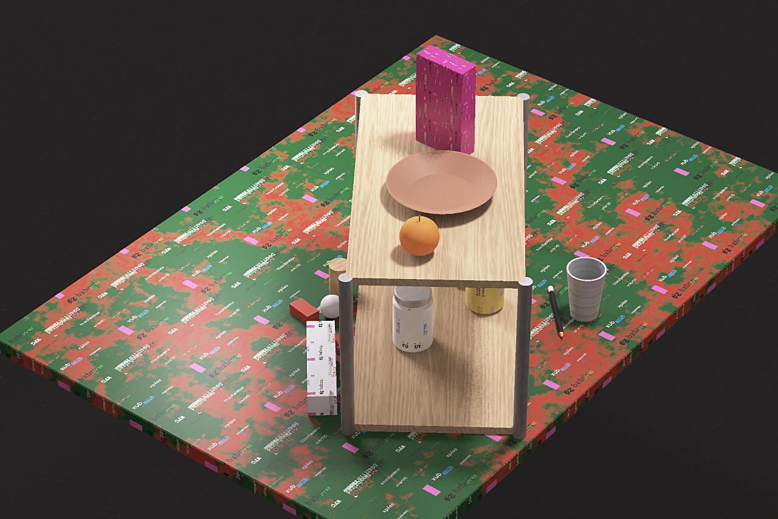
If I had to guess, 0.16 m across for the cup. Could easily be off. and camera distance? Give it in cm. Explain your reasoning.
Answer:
Physical span ≈ 5.6 cm
Edges: (568, 289), (602, 289)
Apparent span = 602 - 568 = 34 px
Focal length ≈ 2410 px
Depth = focal length · physical span / apparent span = 2410 · 5.6 / 34 = 396.9 cm
